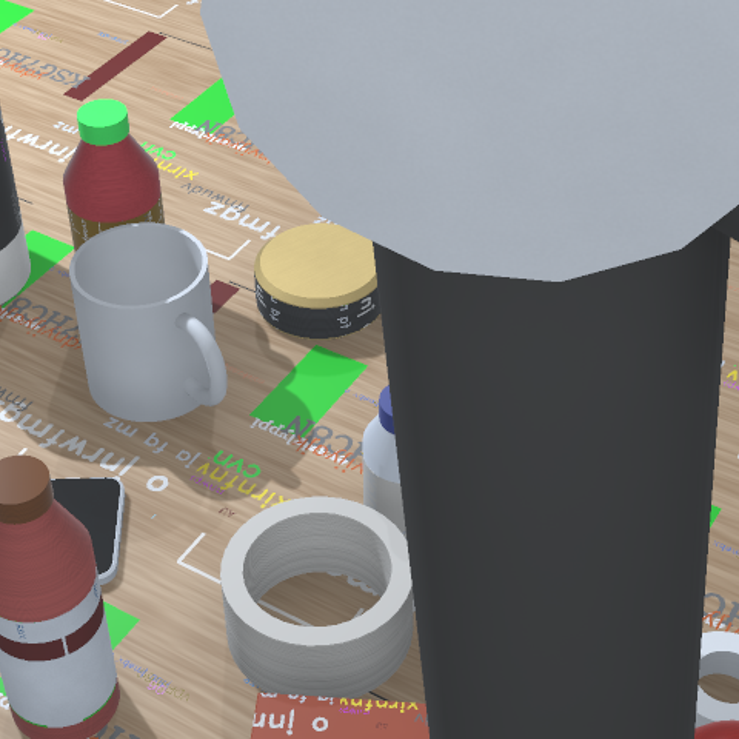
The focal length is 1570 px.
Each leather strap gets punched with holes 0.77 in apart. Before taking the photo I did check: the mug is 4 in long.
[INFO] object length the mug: 4 in.
